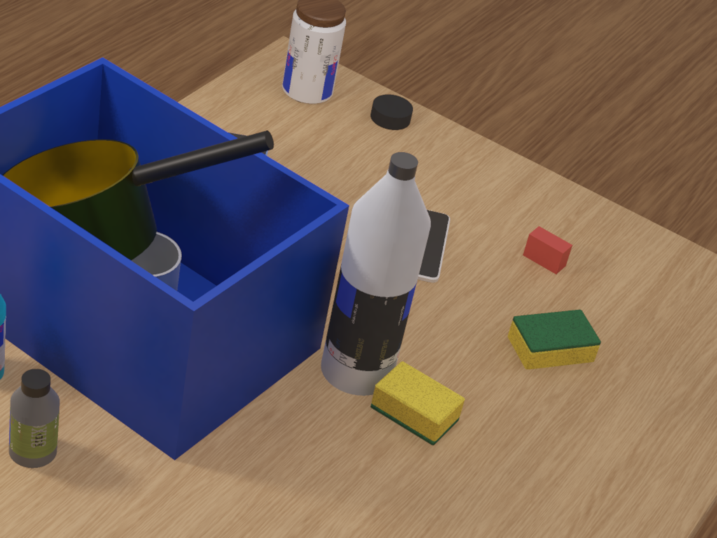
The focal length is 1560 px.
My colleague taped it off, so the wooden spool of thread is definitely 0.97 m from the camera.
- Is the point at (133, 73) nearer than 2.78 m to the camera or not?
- no
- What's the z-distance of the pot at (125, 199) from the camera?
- approx. 1.74 m
